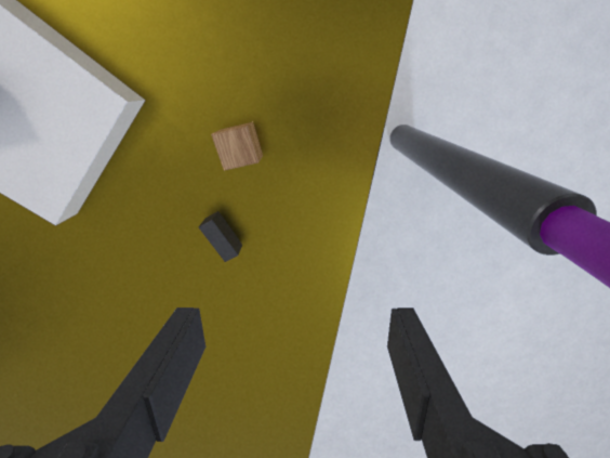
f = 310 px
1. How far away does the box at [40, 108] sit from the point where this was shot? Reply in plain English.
The box at [40, 108] has a depth from the camera of 32.7 cm.
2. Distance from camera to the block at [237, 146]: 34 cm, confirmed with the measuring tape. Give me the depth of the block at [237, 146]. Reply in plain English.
The distance between the lens and the block at [237, 146] is 34 cm.
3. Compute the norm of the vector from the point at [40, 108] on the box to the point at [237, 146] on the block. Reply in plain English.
A straight line from the point at [40, 108] on the box to the point at [237, 146] on the block would be 19.8 cm long.
